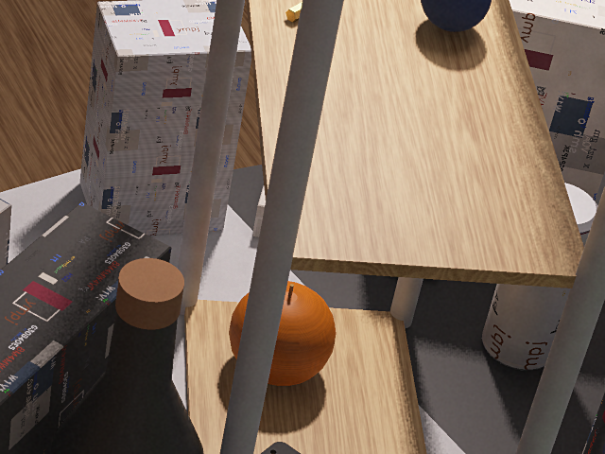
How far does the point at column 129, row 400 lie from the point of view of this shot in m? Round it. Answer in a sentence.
The depth is 0.84 m.
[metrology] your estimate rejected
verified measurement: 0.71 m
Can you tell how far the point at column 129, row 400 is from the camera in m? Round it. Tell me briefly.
Depth: 0.71 m.
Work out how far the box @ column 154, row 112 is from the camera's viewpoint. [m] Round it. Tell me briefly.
1.04 m from the camera.
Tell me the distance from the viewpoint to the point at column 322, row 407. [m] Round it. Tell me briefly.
1 m from the camera.
